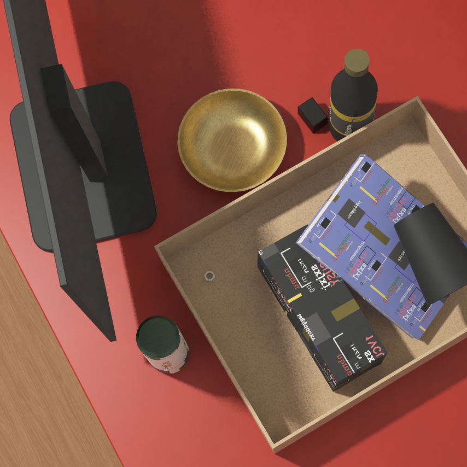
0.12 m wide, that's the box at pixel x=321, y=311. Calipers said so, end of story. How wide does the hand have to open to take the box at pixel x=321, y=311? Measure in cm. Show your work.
Physical size: about 12.0 cm, as given
So the width is 12.0 cm.
